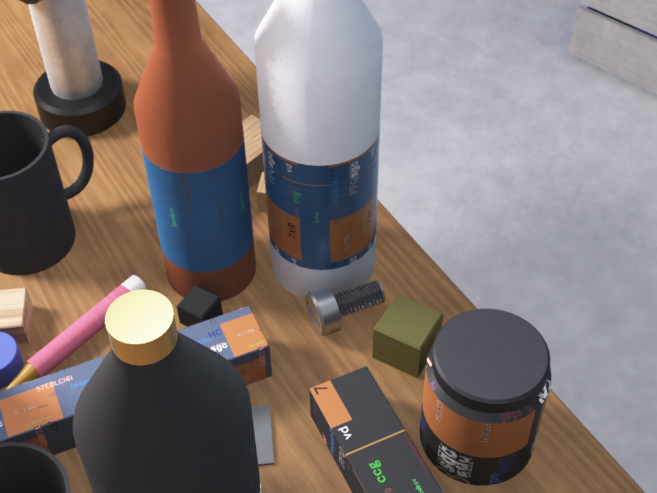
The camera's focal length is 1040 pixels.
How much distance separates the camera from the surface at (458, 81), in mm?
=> roughly 2256 millimetres
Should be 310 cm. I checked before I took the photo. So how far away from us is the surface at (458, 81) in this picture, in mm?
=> 3100 millimetres
